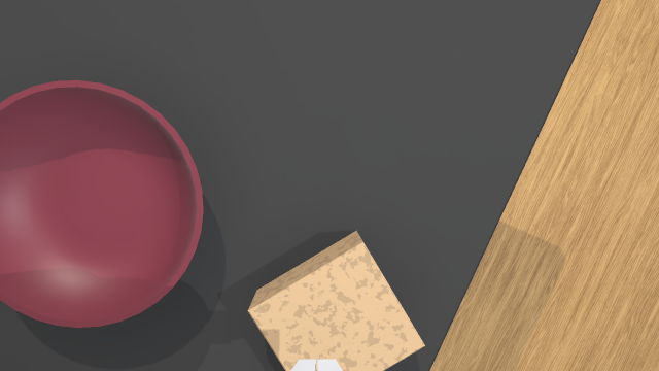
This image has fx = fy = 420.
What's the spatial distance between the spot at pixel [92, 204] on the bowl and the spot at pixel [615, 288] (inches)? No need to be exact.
Straight line: 50 inches.
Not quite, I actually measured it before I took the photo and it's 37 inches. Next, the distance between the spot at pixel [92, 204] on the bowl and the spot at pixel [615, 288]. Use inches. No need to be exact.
I get 37 inches.
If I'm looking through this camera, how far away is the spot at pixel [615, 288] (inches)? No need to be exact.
That's 32 inches.
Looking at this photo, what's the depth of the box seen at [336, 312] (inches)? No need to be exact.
The camera is 6 inches from the box seen at [336, 312].
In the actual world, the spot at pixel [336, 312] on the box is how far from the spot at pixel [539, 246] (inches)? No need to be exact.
Straight line: 30 inches.
